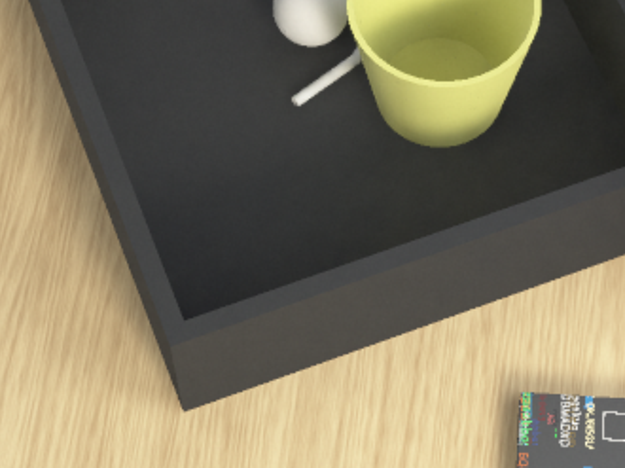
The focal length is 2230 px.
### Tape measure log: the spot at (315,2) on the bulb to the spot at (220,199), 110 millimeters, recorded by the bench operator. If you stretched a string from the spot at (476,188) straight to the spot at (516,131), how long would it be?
39 millimeters

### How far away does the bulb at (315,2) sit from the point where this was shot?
1121 millimeters

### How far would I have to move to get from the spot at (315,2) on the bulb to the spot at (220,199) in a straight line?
110 millimeters

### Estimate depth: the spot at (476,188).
1114 millimeters

